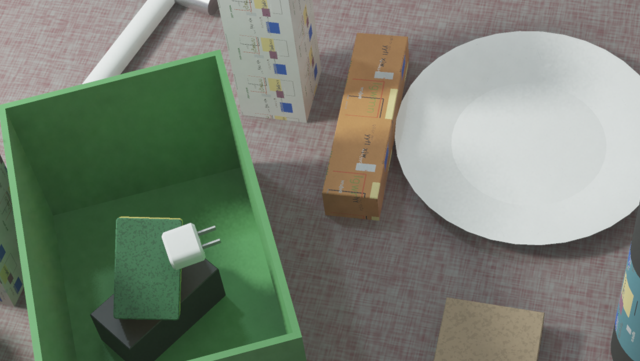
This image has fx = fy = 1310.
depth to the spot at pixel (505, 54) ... 1325 mm
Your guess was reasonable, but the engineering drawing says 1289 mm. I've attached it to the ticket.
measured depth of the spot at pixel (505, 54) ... 1289 mm
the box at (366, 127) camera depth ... 1222 mm
